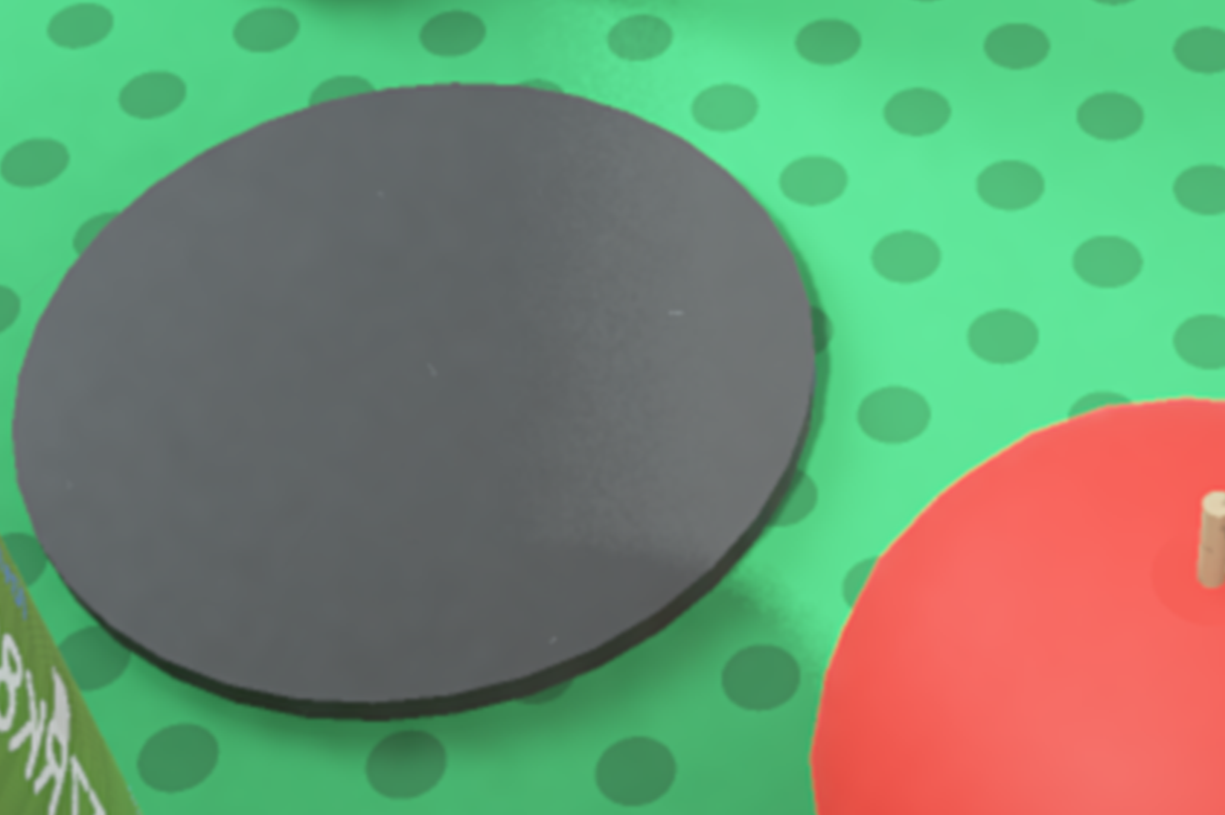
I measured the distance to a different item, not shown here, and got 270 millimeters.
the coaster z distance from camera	320 millimeters
